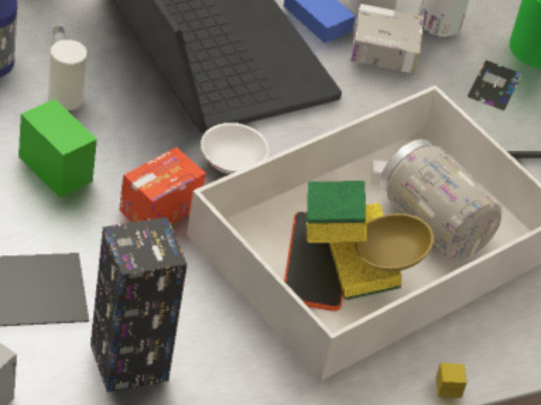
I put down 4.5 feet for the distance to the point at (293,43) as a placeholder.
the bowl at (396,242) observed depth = 7.1 feet
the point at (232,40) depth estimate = 8 feet
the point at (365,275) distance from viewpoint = 7 feet
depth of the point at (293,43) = 8.1 feet
